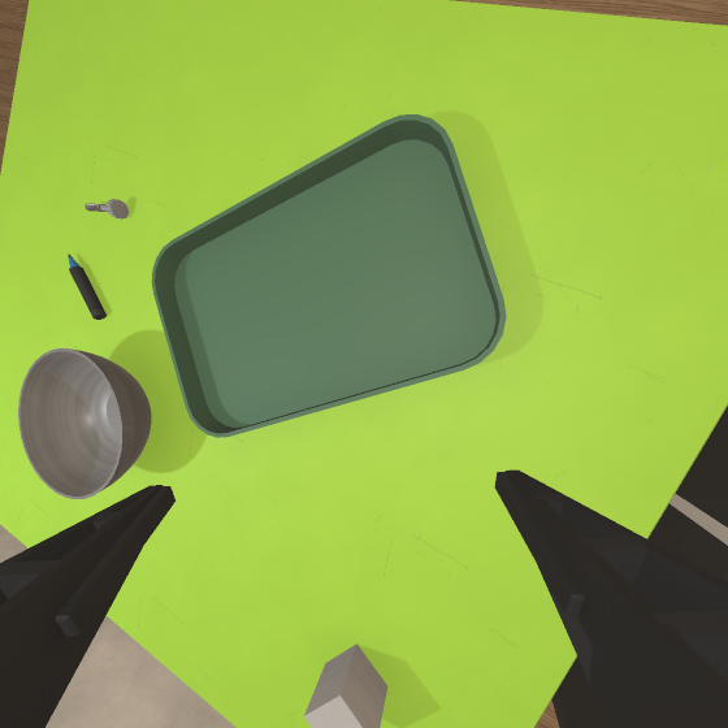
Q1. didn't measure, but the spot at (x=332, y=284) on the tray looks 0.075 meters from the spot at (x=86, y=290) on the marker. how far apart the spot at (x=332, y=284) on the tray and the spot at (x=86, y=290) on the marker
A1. Looks like 0.306 meters.

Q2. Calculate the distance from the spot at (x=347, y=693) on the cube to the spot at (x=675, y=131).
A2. They're about 0.485 meters apart.

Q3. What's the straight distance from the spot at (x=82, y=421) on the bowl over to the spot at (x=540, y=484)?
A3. Roughly 0.474 meters.

